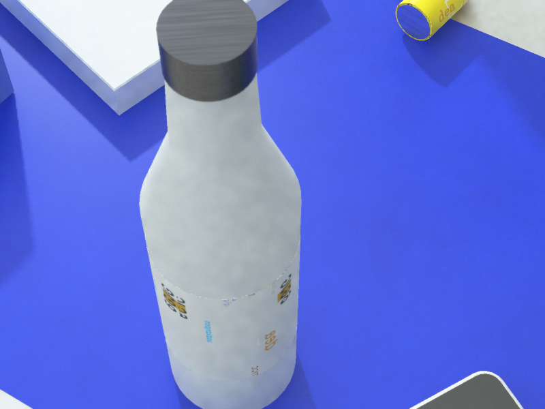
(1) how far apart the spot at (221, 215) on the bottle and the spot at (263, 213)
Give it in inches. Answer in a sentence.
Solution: The segment joining the spot at (221, 215) on the bottle and the spot at (263, 213) has a length of 0.6 inches.
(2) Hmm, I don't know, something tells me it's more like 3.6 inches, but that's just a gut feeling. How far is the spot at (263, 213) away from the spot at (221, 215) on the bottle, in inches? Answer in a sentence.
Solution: A string stretched from the spot at (221, 215) on the bottle to the spot at (263, 213) would measure 0.6 inches.
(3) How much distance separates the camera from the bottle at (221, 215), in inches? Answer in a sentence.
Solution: The z-distance from the camera to the bottle at (221, 215) is 14.3 inches.
